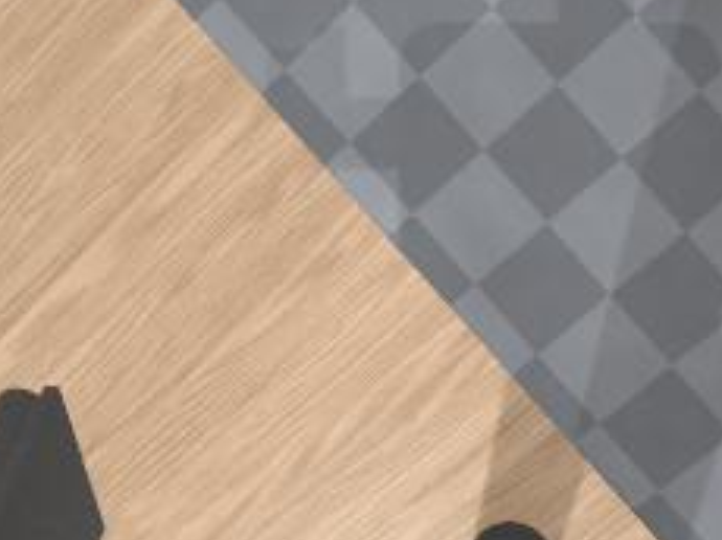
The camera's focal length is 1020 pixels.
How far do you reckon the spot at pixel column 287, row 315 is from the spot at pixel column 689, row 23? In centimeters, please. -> 73.2 cm
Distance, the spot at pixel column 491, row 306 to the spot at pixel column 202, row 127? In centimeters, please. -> 69.6 cm
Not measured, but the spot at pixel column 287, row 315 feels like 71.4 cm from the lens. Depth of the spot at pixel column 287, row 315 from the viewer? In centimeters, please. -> 107.3 cm
